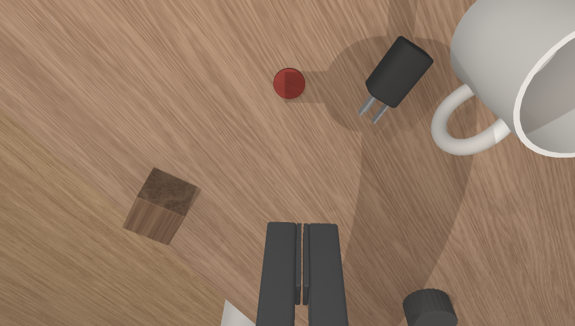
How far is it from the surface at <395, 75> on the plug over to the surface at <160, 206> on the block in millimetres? 204mm
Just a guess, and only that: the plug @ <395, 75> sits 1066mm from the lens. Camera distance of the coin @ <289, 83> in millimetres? 259mm
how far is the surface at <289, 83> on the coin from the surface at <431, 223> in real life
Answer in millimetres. 200mm
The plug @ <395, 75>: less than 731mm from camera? yep
